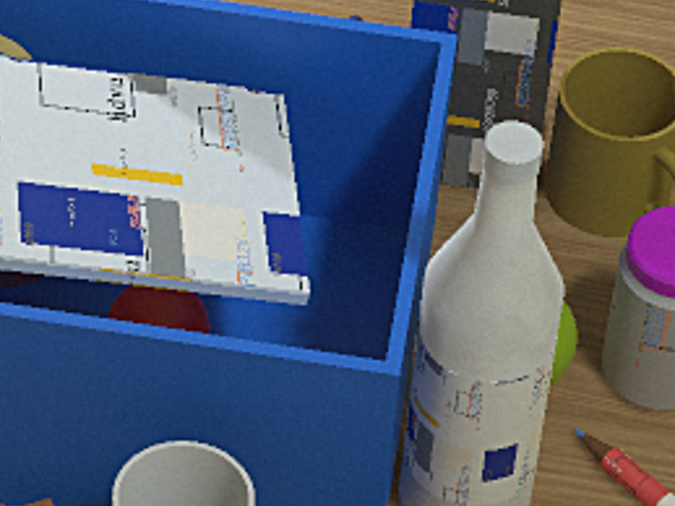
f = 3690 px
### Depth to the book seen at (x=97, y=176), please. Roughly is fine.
7 feet

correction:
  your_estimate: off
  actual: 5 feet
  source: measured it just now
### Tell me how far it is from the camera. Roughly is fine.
5 feet

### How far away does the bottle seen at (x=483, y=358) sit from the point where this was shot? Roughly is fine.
5 feet

